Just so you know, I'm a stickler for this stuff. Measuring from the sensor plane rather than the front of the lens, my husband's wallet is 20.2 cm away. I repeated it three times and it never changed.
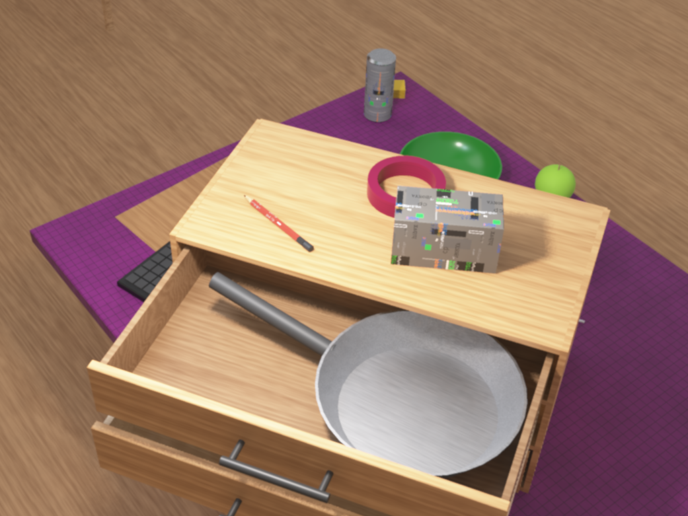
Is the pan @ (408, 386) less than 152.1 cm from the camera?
yes
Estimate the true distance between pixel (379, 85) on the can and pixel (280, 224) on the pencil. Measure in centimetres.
66.1 cm
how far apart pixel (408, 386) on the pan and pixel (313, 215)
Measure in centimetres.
25.3 cm
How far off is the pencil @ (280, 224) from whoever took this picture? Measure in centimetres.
125.7 cm
